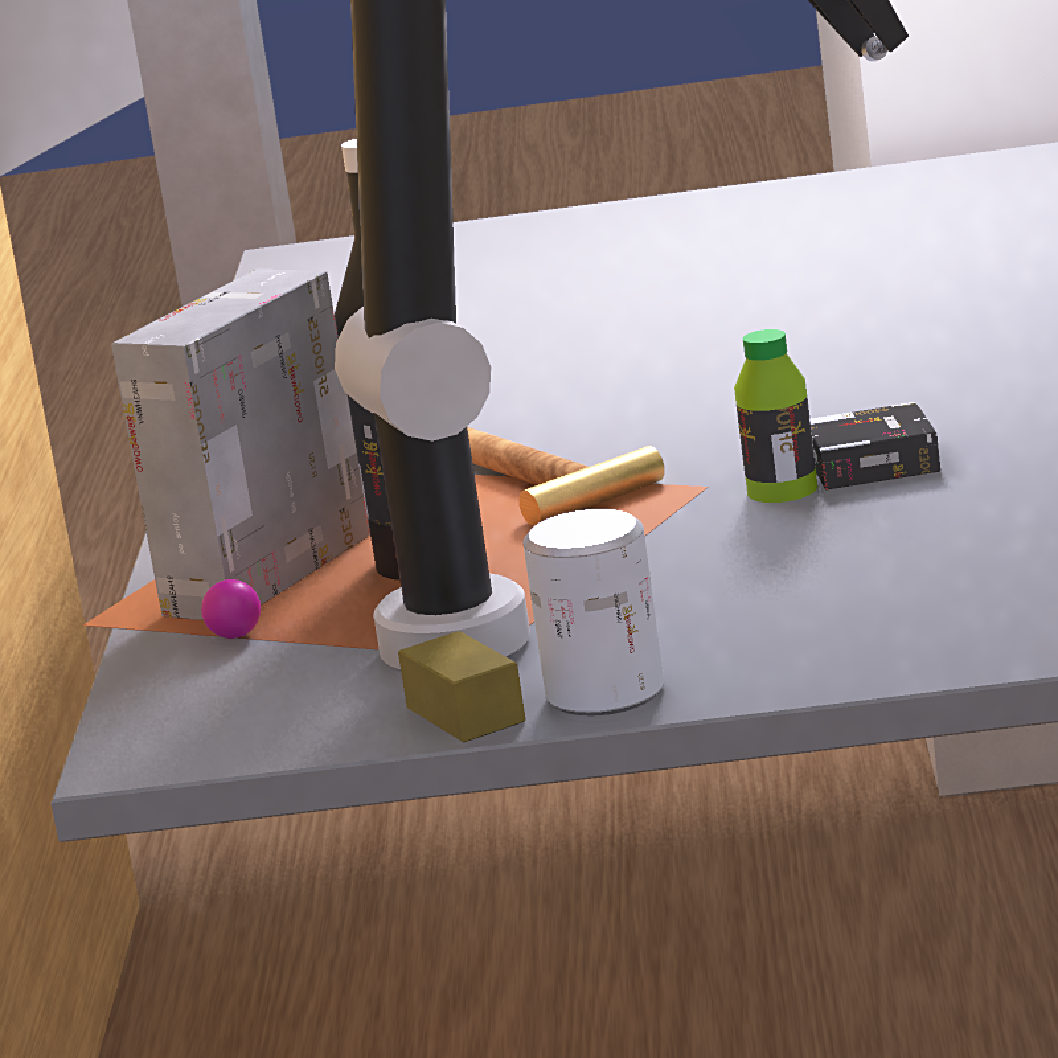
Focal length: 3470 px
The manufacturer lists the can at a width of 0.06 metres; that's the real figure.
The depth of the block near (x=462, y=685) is 1.72 metres.
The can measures 0.06 metres across.
